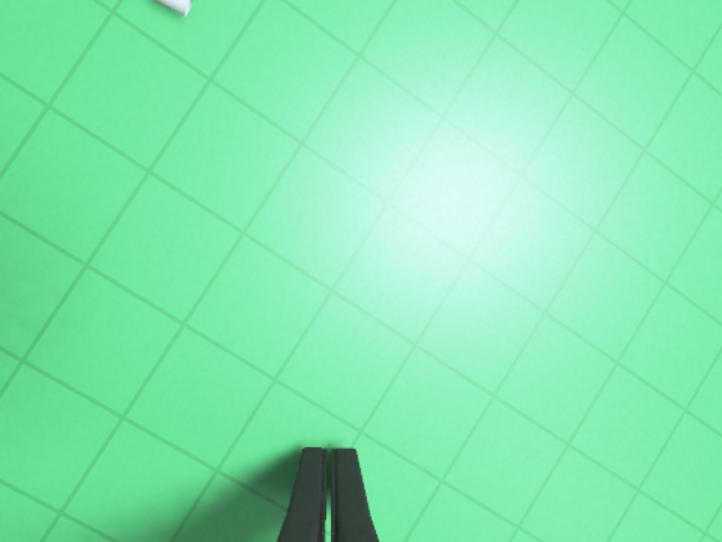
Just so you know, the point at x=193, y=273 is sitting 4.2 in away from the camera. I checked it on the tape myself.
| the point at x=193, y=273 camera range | 4.2 in. |
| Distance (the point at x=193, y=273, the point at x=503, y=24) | 2.8 in. |
